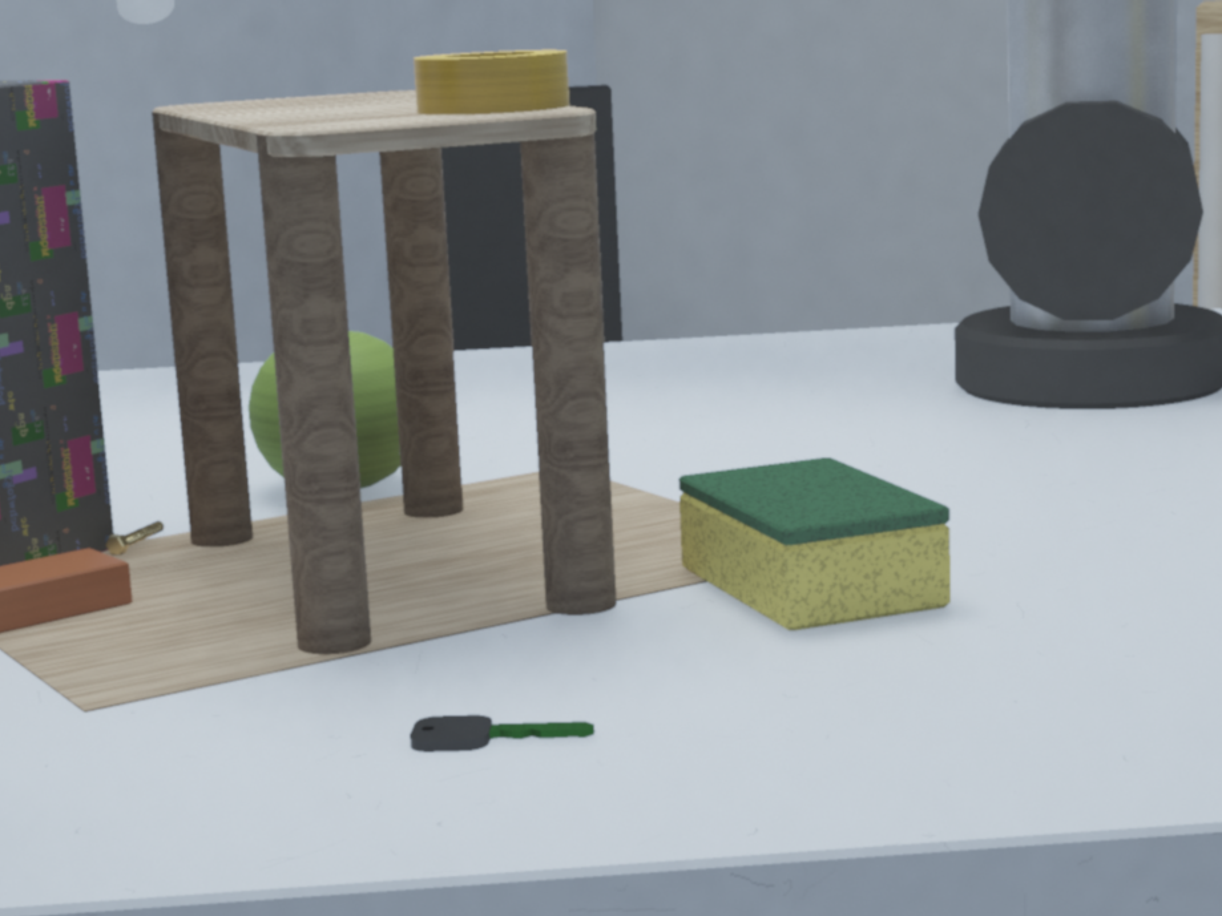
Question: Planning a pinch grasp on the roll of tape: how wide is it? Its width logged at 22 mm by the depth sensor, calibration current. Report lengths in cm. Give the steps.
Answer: Actual size = 2.2 cm, as given
Answer: 2.2 cm
